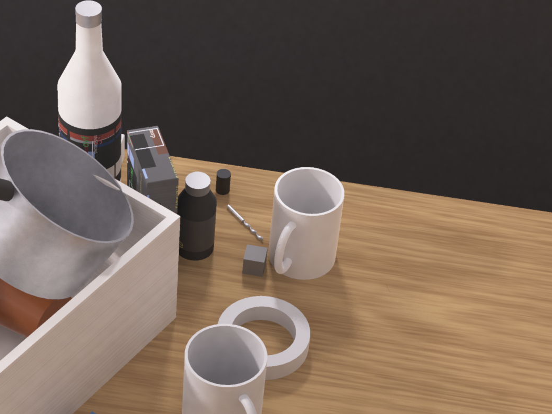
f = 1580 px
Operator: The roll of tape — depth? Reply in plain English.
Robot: 1.88 metres or so.
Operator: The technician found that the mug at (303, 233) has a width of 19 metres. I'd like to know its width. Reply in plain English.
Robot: It looks closer to 0.08 metres, so I'd double-check that 19 metres.
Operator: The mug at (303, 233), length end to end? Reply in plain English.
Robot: It's about 0.14 metres long.
